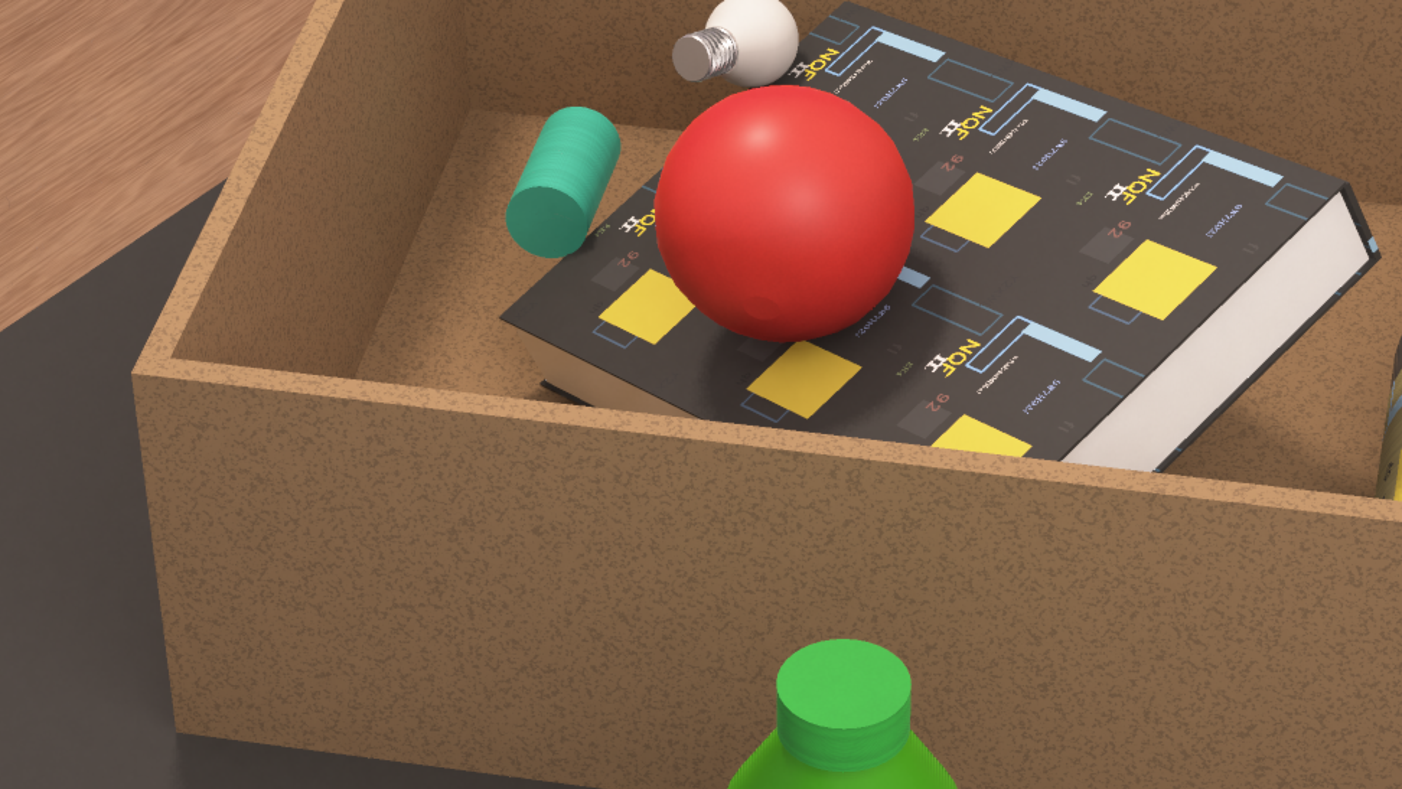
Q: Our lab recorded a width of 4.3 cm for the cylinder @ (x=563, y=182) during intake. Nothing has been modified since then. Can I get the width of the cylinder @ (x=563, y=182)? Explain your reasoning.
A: Actual size ≈ 4.3 cm (from the question)
Answer: 4.3 cm
